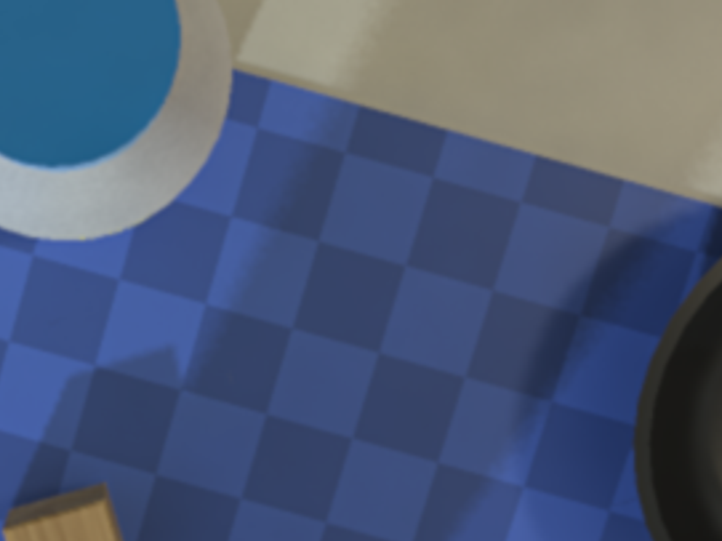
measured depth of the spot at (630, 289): 30.8 cm
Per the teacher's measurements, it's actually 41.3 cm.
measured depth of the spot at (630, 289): 41.3 cm
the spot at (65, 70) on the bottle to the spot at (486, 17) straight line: 19.6 cm
